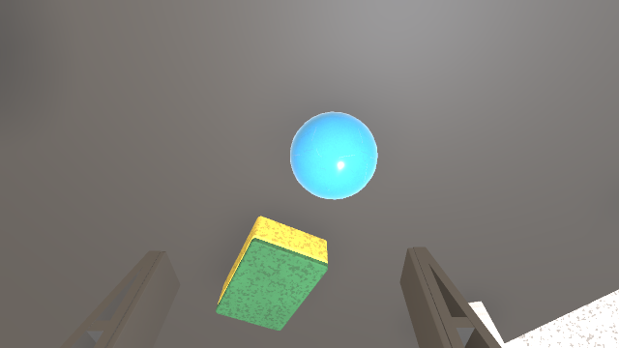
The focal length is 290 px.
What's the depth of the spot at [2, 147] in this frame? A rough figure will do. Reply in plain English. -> The range from the camera to the spot at [2, 147] is 22 centimetres.
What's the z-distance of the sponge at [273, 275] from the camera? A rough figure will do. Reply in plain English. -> The camera sees the sponge at [273, 275] at a depth of 24 centimetres.
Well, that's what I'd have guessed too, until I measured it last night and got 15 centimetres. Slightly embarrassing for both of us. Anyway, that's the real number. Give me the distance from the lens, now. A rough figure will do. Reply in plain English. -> The depth of the sponge at [273, 275] is 15 centimetres.
